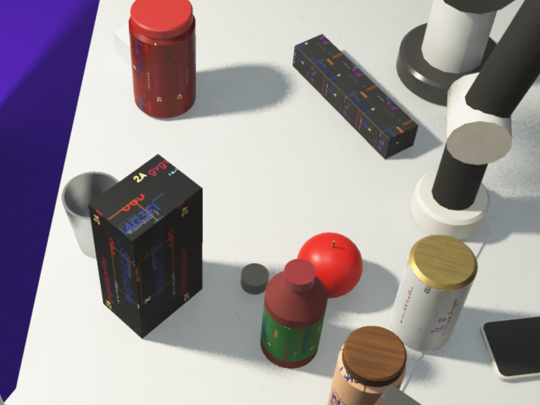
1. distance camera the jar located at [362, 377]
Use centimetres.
around 80.9 centimetres
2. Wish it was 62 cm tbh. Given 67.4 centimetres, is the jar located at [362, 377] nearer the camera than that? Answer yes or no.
no
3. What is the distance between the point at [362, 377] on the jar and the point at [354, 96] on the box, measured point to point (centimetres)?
around 46.2 centimetres
